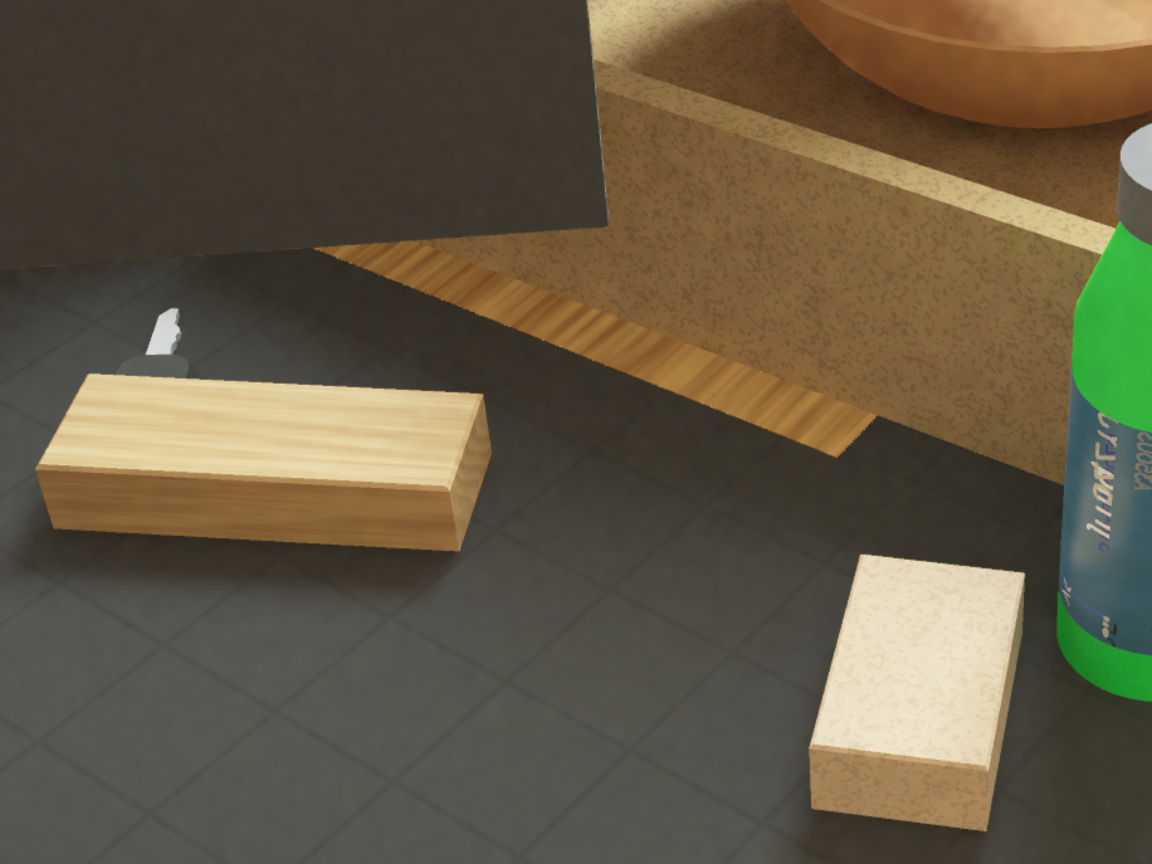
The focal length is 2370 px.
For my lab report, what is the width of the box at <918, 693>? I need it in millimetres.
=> 41 millimetres
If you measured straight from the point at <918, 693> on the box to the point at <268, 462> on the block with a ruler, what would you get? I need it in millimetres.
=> 177 millimetres
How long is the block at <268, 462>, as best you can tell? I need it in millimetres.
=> 108 millimetres
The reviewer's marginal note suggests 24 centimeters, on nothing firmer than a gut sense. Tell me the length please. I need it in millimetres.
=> 108 millimetres
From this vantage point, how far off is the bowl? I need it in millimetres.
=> 780 millimetres
